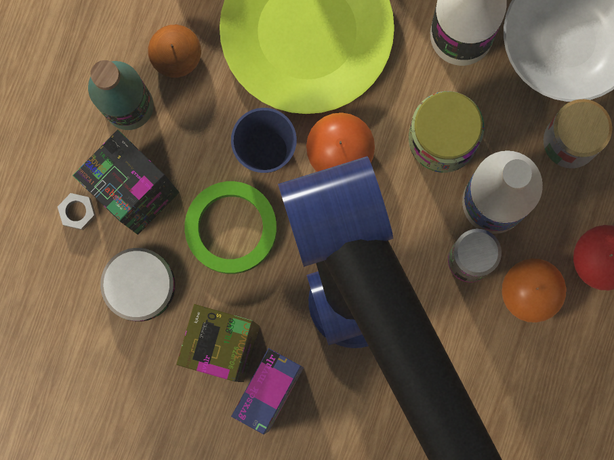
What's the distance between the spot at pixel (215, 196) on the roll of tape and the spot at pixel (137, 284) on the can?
0.14 meters.
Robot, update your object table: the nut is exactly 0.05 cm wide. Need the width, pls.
It looks closer to 0.05 meters, so I'd double-check that 0.05 cm.
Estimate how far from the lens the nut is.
2.26 meters.
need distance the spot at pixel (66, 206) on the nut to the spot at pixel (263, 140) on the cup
0.25 meters.
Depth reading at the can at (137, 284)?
2.23 meters.
